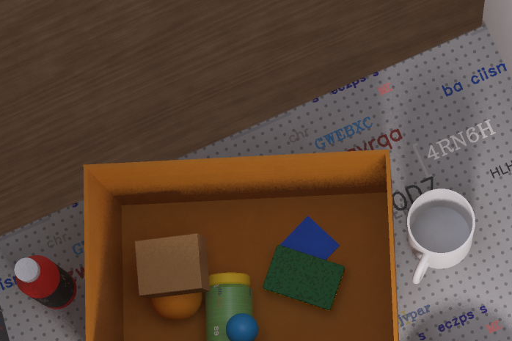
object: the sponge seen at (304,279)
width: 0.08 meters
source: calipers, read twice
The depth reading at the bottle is 2.36 meters.
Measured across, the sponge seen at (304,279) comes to 0.08 meters.
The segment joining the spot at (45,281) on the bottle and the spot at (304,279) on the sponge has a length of 0.42 meters.
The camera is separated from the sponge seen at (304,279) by 2.46 meters.
